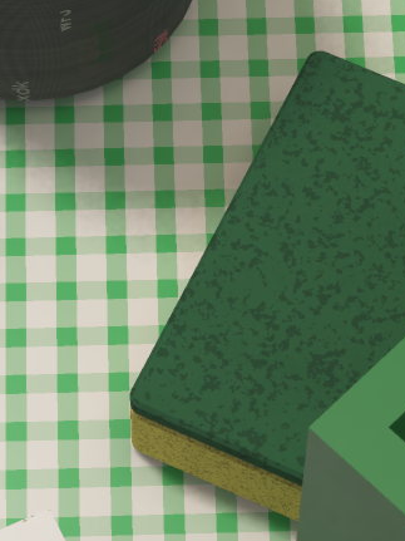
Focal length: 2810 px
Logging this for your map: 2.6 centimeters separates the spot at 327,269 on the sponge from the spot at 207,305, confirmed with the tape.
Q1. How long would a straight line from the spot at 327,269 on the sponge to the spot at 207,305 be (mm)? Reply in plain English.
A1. The stated value is 26 millimeters.

